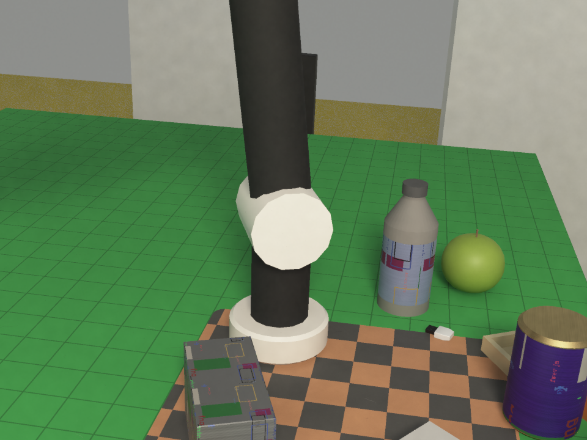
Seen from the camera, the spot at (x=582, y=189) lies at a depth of 2.296 meters.
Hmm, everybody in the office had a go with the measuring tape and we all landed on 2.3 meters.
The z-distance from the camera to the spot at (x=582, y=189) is 2.3 meters.
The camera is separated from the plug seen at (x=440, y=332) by 0.888 meters.
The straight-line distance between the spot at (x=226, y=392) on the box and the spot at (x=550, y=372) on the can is 0.293 meters.
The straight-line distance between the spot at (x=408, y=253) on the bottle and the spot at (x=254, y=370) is 0.296 meters.
